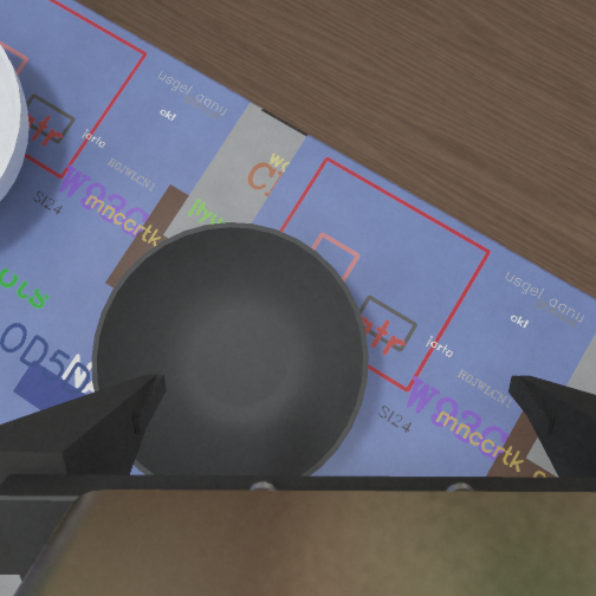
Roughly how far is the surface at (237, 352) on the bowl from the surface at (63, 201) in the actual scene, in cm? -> 16.3 cm
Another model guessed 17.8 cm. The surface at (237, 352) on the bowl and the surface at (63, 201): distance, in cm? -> 16.3 cm
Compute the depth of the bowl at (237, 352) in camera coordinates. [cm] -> 27.9 cm
